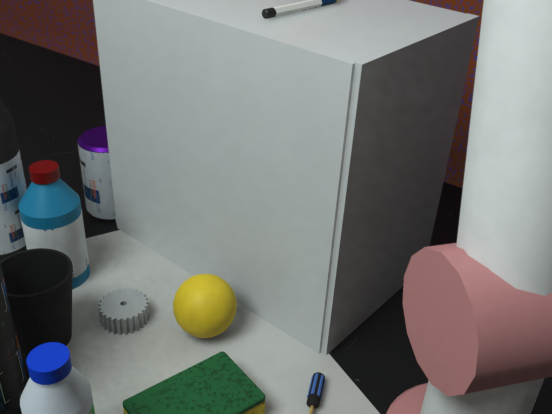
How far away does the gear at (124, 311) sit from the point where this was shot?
Approximately 67 centimeters.
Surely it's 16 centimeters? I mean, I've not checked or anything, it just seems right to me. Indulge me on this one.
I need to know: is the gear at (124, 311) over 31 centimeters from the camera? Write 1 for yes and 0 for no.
1
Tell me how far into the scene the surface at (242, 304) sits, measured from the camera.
Approximately 71.6 centimeters.
